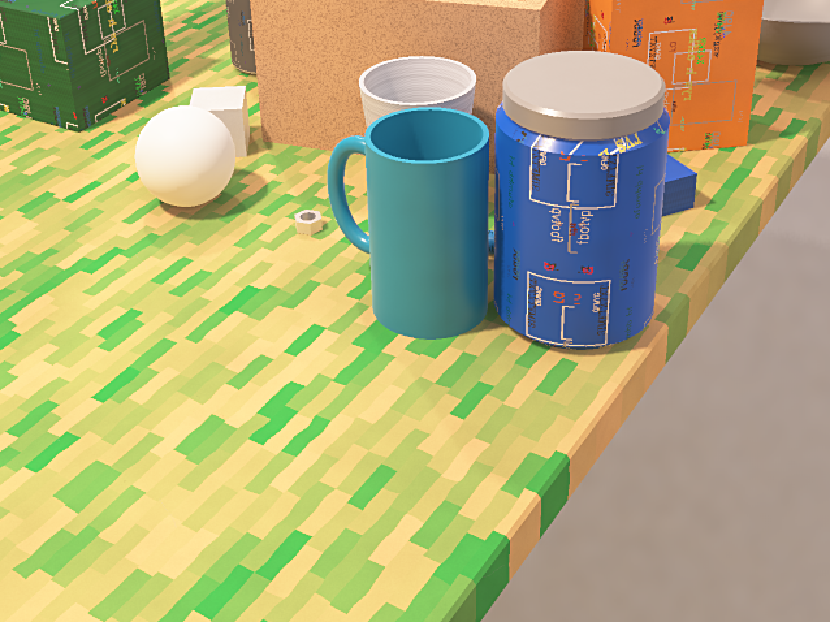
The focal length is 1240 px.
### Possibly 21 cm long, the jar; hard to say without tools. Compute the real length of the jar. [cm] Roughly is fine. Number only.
16

